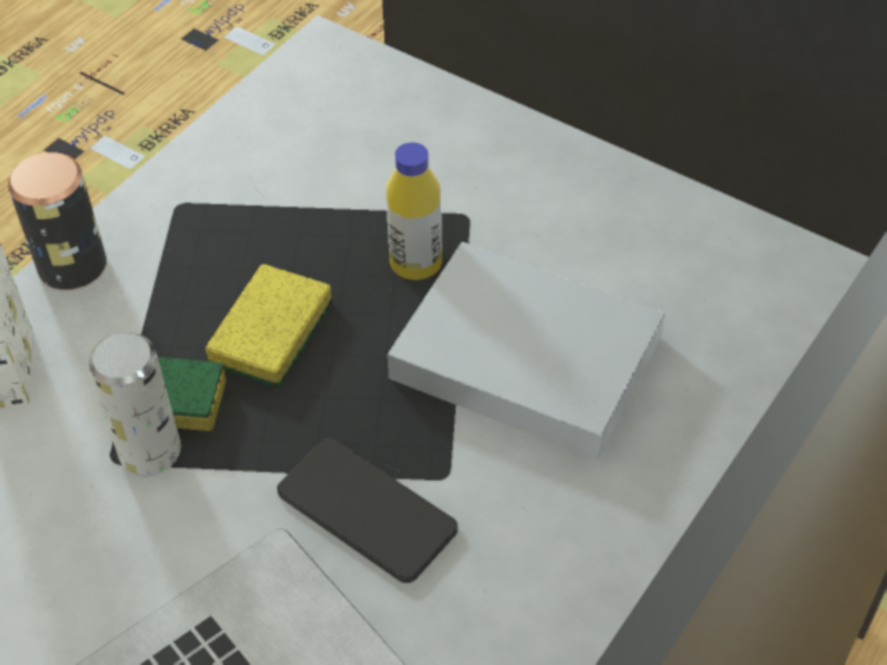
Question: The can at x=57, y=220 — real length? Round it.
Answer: About 13 cm.

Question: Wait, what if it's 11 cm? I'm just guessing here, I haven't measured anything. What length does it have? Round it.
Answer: About 13 cm.

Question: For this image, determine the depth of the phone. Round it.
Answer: About 119 cm.

